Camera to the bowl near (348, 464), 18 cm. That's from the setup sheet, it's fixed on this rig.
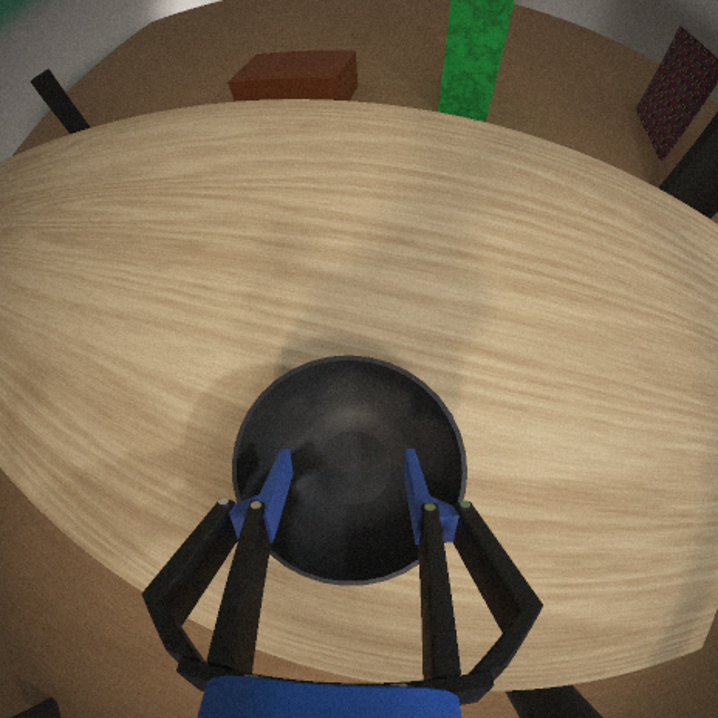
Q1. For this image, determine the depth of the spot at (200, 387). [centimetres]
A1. The depth is 20 cm.

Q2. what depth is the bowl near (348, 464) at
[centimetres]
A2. The stated value is 18 cm.

